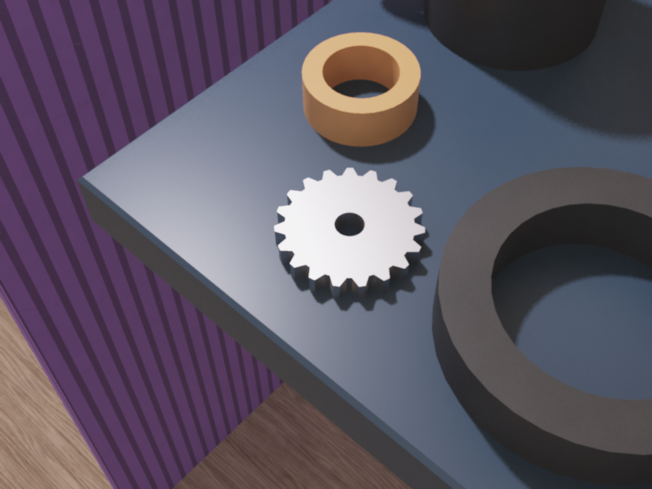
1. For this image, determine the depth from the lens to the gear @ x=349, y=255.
30.6 cm
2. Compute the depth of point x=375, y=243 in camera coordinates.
30.9 cm
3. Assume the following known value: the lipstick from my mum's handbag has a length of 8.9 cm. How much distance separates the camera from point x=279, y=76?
37.5 cm
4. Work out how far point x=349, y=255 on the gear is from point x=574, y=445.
10.3 cm
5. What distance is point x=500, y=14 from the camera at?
35.4 cm
